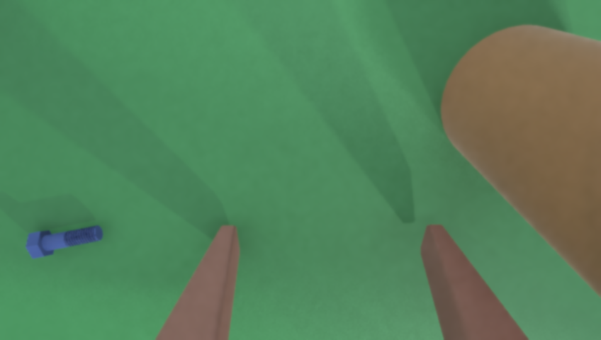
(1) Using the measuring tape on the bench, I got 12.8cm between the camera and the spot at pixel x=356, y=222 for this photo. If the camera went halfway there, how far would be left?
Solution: 6.4cm.
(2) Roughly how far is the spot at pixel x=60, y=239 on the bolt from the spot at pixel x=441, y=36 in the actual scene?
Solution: Around 11.4cm.
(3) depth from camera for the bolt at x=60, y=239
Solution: Around 11.8cm.
